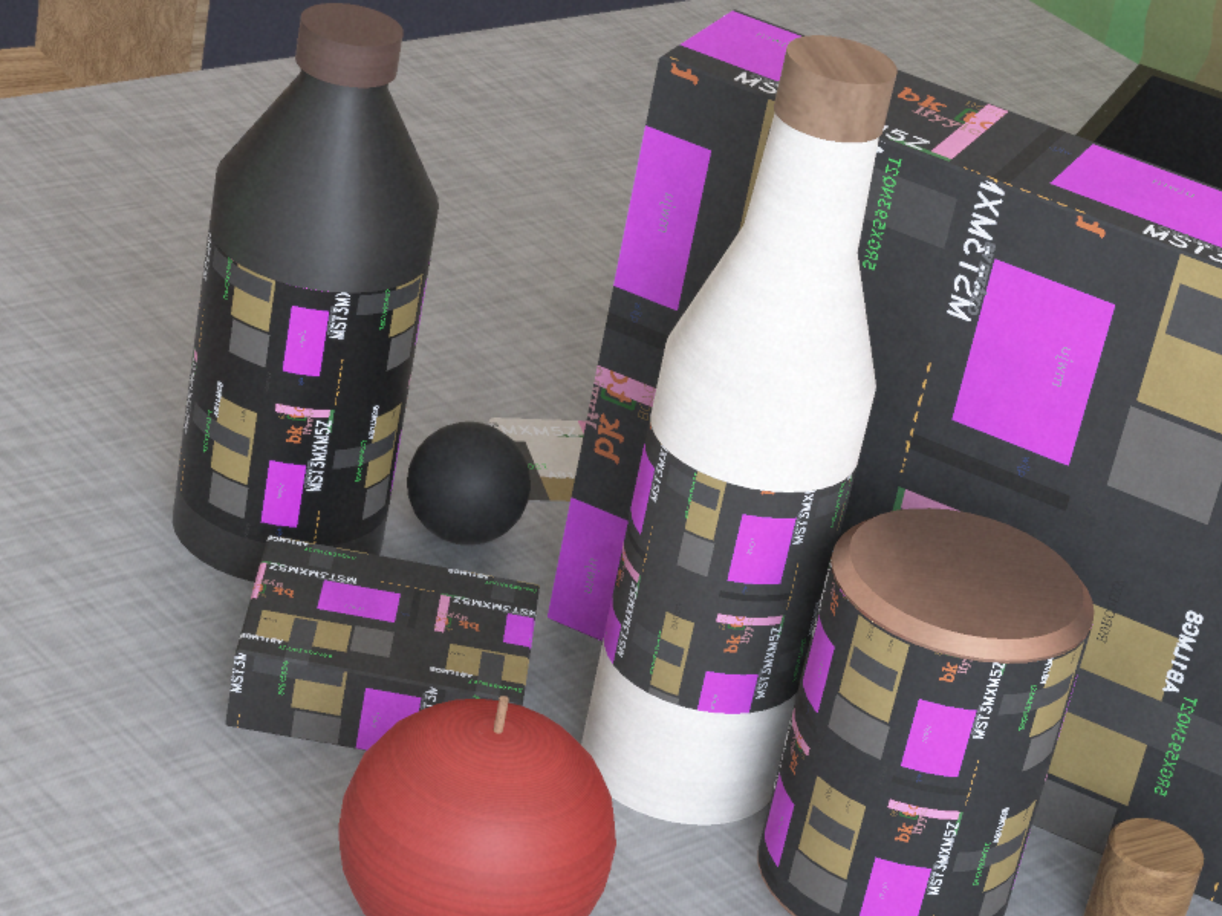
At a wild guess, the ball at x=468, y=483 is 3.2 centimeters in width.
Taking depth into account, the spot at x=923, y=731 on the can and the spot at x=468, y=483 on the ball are 22.3 centimeters apart.
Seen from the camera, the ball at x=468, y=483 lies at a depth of 106.4 centimeters.
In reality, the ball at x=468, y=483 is 3.9 centimeters wide.
